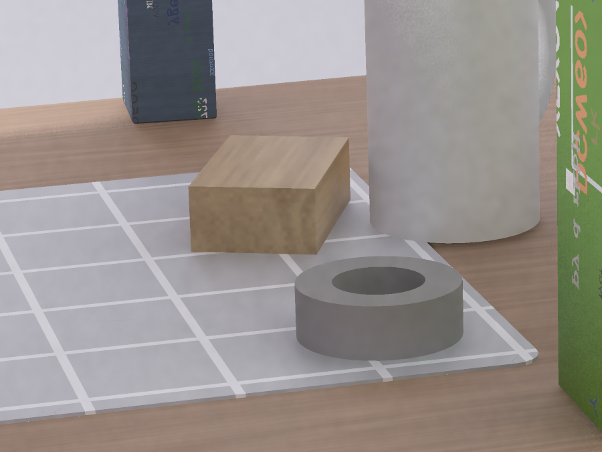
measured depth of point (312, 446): 90.4 centimeters
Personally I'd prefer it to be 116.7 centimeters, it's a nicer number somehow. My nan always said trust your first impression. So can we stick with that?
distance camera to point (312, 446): 90.4 centimeters
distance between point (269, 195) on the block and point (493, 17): 10.6 centimeters
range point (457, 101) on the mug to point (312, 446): 22.4 centimeters
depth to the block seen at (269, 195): 109.3 centimeters
